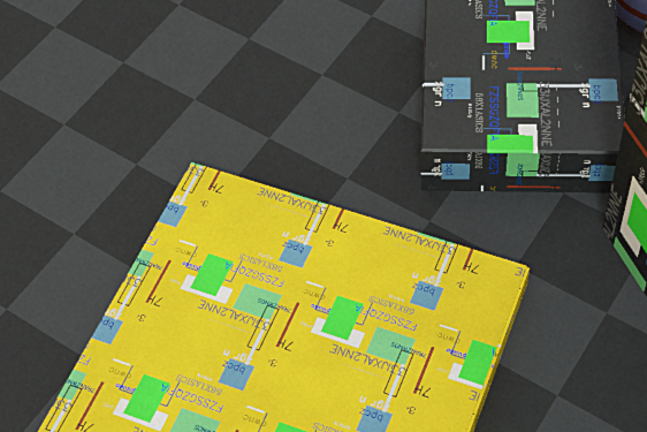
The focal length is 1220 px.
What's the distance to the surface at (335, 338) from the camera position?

Its depth is about 42.3 centimetres.

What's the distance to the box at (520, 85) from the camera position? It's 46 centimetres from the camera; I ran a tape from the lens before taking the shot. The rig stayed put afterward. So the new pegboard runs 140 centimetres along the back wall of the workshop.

That's 46 centimetres.

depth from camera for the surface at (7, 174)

49.1 centimetres from the camera.

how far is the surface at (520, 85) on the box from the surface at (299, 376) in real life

It comes to 13.9 centimetres.

